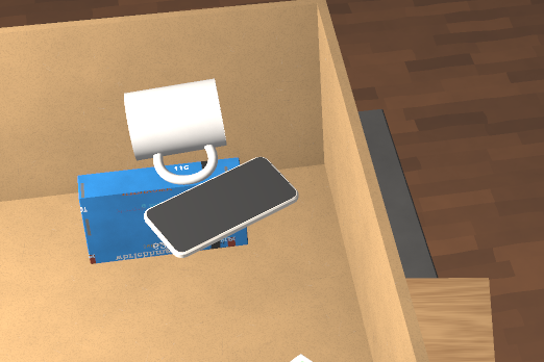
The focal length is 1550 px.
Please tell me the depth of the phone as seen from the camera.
157 cm.
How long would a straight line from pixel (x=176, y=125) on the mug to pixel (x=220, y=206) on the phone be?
10 cm.
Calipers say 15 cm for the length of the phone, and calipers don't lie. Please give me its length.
15 cm.
